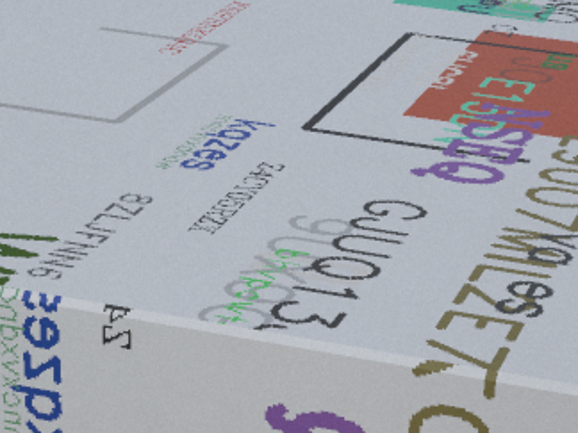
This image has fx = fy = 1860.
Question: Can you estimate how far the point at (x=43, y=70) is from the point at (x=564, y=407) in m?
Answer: approx 0.116 m

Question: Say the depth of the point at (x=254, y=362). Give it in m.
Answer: I'd estimate 0.193 m.

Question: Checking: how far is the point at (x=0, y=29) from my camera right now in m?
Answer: Roughly 0.291 m.

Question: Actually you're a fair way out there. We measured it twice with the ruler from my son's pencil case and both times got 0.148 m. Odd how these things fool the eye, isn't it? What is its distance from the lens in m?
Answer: 0.148 m, going by the figure you gave.

